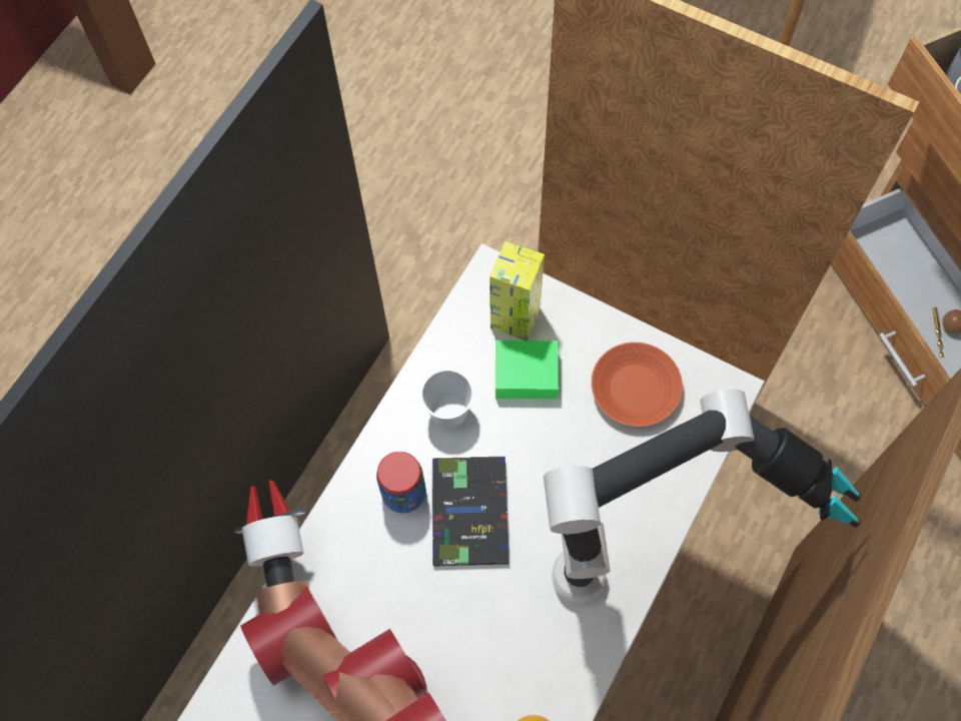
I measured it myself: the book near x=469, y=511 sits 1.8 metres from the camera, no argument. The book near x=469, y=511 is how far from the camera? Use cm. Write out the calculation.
Distance = 180.0 cm, as given
Answer: 180.0 cm
